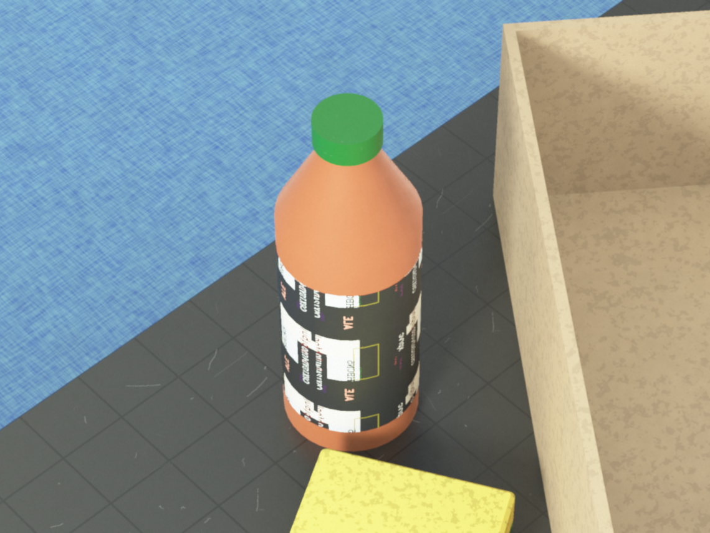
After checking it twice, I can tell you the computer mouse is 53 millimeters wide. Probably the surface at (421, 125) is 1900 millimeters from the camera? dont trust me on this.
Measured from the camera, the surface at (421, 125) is 2120 millimeters away.
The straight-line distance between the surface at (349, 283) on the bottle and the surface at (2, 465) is 203 millimeters.
